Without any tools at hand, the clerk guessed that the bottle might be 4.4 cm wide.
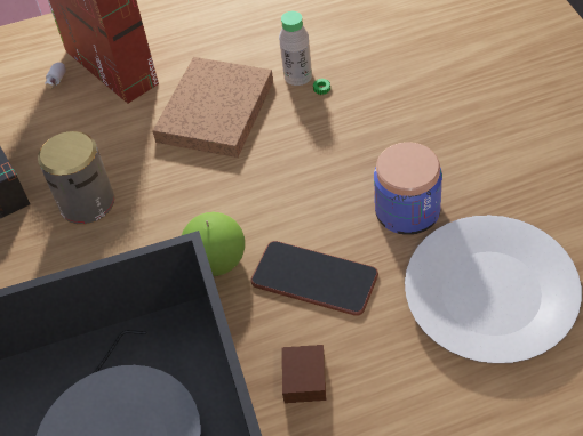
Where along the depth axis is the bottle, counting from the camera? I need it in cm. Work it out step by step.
True size ≈ 4.1 cm
Opposite edges: (280, 50), (308, 46)
Size in the image = √((308 - 280)² + (50 - 46)²) = 28 px
Focal length ≈ 960 px
Distance from the camera = focal length × true size / size in the image = 960 × 4.1 / 28 = 140.6 cm
